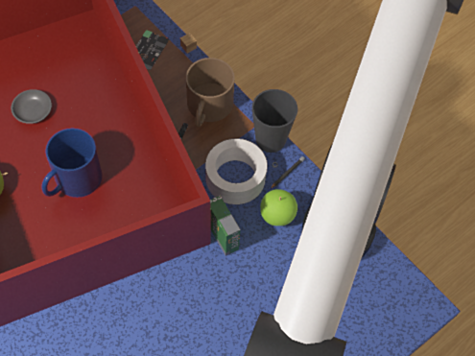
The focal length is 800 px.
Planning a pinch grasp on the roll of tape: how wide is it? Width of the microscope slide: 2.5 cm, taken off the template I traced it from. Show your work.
Depth: about 145.4 cm
Edges: (206, 171), (265, 171)
Apparent size = 265 - 206 = 59 px
Physical size = depth * apparent size / focal length = 145.4 * 59 / 800 = 10.7 cm
